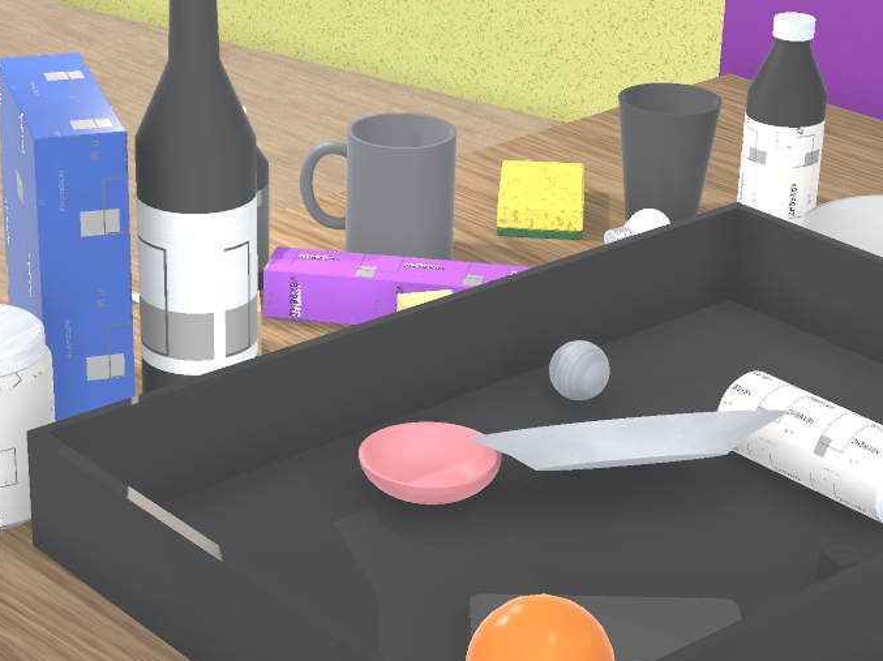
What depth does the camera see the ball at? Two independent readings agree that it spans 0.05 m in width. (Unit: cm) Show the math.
Actual size: about 5.0 cm (from the question)
Opposite edges: (549, 370), (608, 370)
Size in the image = 608 - 549 = 59 px
Focal length: about 2260 px
Depth = focal length * actual size / size in the image = 2260 * 5.0 / 59 = 191.5 cm
